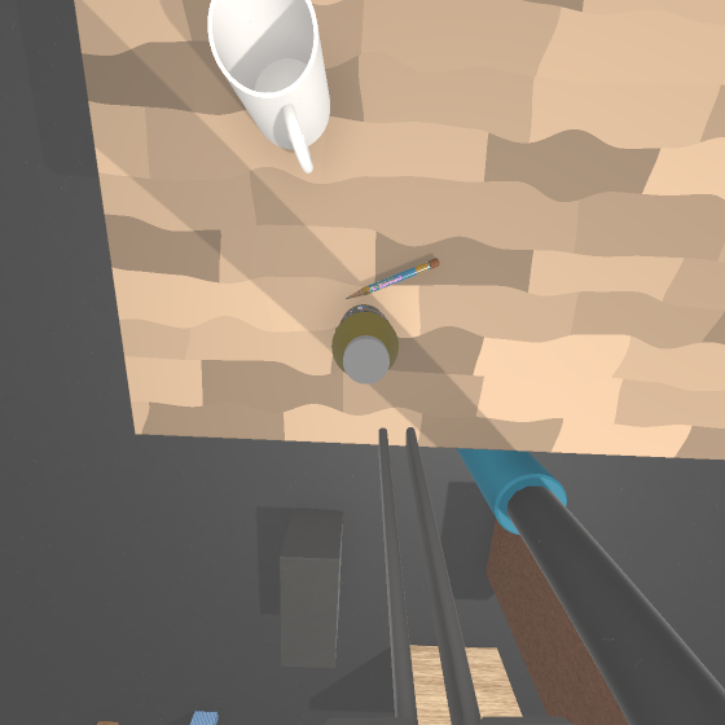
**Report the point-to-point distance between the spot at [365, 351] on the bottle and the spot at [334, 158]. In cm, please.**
About 22.6 cm.

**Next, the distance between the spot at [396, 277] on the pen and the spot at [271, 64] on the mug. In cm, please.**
About 22.4 cm.

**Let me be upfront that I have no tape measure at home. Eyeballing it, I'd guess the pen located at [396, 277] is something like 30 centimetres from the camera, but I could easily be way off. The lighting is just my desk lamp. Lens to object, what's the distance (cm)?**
About 32.7 cm.

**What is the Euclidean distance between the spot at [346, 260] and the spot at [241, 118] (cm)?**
About 16.4 cm.

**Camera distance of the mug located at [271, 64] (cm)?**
About 28.5 cm.

